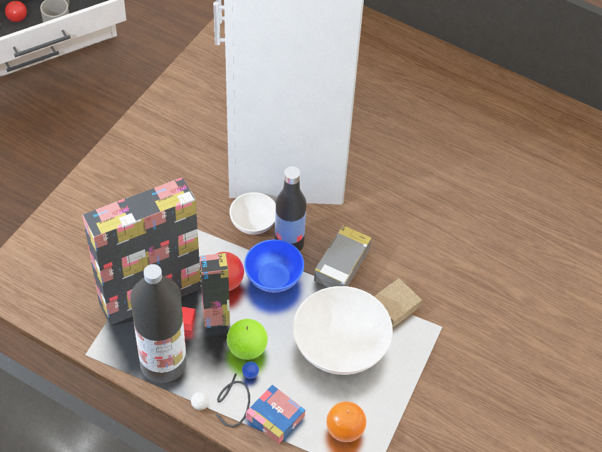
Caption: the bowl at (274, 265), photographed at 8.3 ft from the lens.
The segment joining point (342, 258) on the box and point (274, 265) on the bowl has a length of 0.5 ft.
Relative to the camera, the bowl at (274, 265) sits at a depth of 8.3 ft.
